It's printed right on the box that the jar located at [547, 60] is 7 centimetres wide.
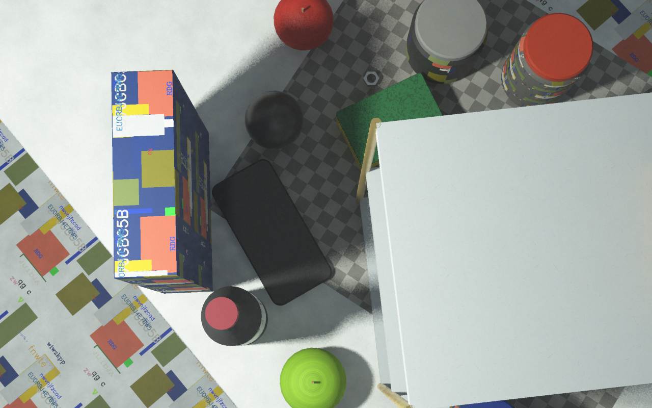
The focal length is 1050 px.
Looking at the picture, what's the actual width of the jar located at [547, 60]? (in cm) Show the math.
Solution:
Actual span ≈ 7.0 cm (from the question)
No estimate is needed, so the answer is 7.0 cm.
